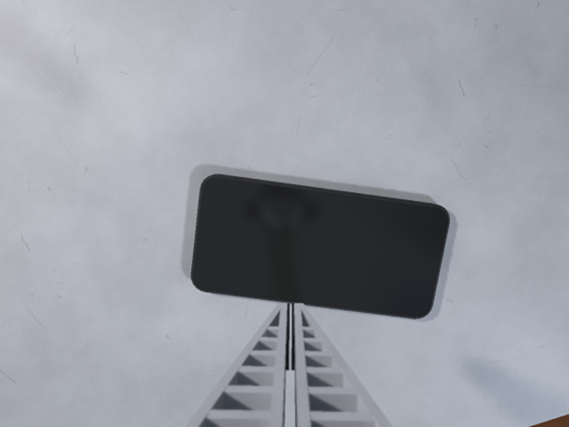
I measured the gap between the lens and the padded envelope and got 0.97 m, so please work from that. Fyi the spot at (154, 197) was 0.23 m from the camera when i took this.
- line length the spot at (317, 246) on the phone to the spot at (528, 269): 0.14 m.
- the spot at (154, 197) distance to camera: 0.23 m.
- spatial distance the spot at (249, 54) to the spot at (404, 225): 0.14 m.
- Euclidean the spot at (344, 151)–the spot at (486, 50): 0.1 m.
